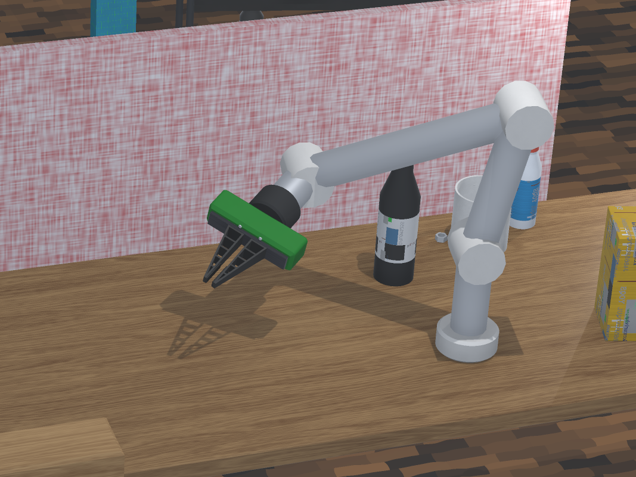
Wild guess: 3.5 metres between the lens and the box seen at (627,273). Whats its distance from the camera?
approx. 3.71 metres

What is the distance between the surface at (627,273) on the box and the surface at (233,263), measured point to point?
approx. 0.56 metres

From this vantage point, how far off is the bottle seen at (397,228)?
approx. 3.81 metres

